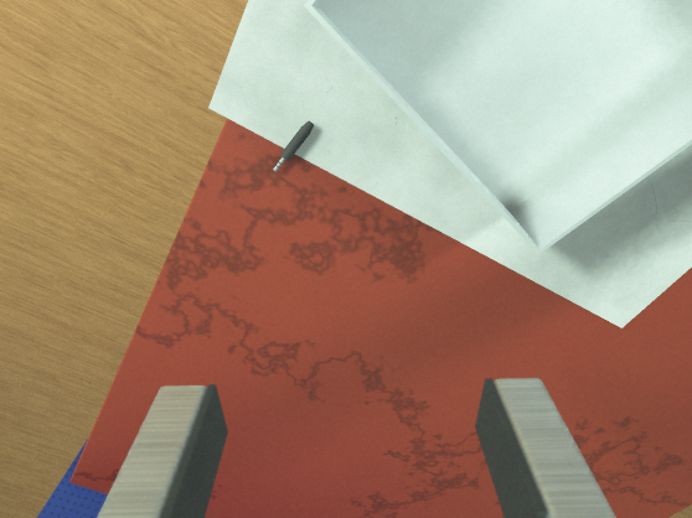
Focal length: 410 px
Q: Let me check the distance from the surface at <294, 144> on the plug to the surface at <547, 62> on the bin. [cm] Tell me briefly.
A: approx 18.6 cm
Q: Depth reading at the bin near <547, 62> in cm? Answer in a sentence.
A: It's 27.6 cm away.
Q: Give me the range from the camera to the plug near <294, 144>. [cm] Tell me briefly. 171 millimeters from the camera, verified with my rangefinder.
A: 17.1 cm.
